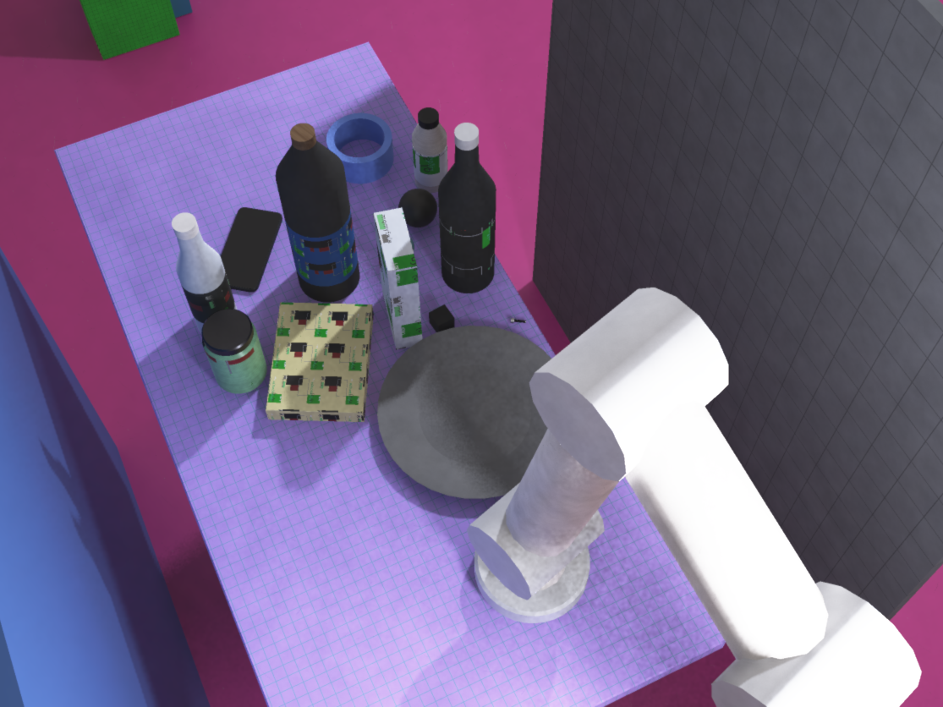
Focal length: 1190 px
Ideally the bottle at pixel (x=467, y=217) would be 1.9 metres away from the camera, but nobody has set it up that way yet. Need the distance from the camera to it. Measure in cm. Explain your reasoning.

Actual span ~ 7.2 cm
Endpoints: (439, 208), (495, 208)
Span in pixels = 495 - 439 = 56 px
Distance from the camera = focal length * actual span / span in pixels = 1190 * 7.2 / 56 = 153.0 cm
